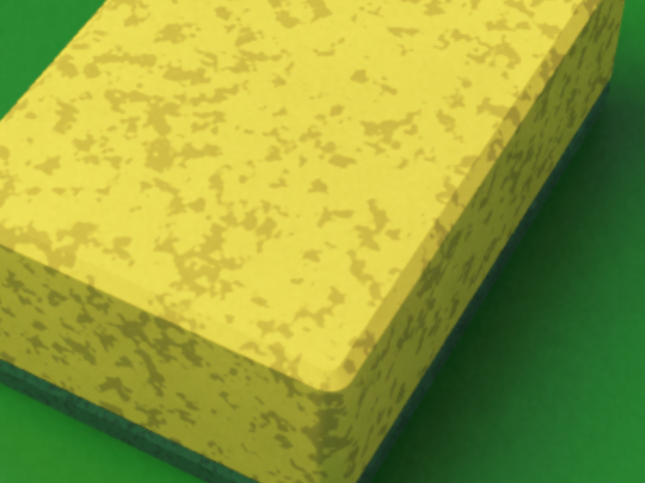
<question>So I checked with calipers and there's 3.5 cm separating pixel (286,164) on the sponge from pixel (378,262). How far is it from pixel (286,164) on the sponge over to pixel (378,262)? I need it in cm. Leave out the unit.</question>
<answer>3.5</answer>
